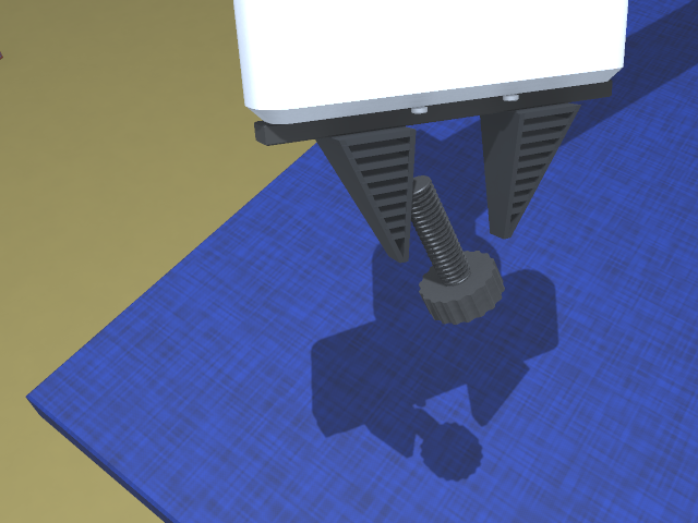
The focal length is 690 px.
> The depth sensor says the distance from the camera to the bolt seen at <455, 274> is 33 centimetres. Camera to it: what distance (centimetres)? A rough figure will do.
33 centimetres.
